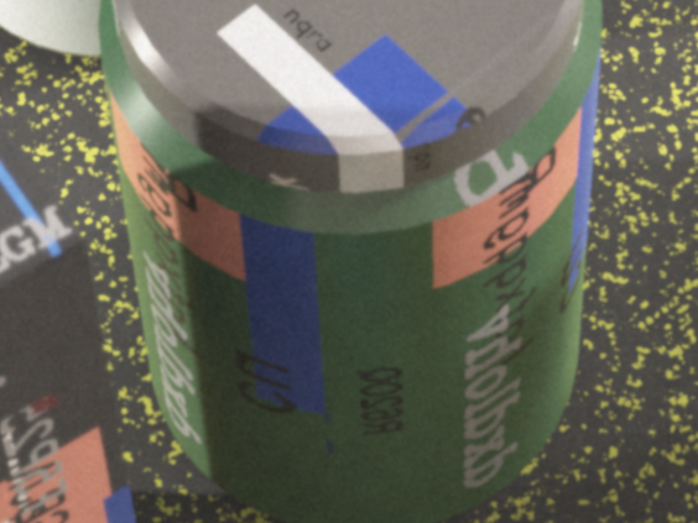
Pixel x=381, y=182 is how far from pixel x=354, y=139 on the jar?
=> Approximately 0.011 m.
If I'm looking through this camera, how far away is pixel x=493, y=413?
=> Close to 0.588 m.
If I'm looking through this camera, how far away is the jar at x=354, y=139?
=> 0.505 m.
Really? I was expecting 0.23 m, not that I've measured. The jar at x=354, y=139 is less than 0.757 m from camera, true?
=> yes
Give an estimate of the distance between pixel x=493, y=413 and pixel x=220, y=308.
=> About 0.06 m.
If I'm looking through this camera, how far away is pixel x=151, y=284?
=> About 0.575 m from the camera.
